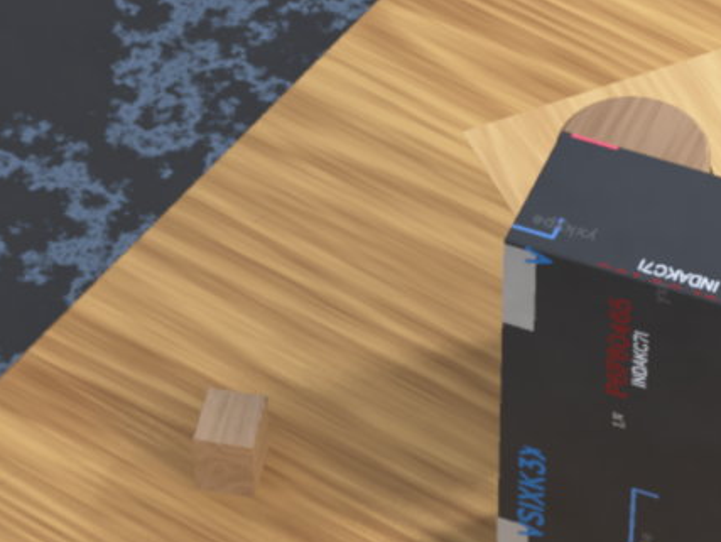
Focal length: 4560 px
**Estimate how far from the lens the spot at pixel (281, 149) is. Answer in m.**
approximately 2.02 m

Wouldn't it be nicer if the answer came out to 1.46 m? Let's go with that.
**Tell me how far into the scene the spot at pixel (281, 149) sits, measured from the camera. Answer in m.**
approximately 2.02 m

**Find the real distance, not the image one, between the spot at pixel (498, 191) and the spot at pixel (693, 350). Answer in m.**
approximately 0.32 m

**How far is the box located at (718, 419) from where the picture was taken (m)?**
approximately 1.71 m

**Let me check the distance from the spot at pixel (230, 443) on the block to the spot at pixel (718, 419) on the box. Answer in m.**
approximately 0.24 m

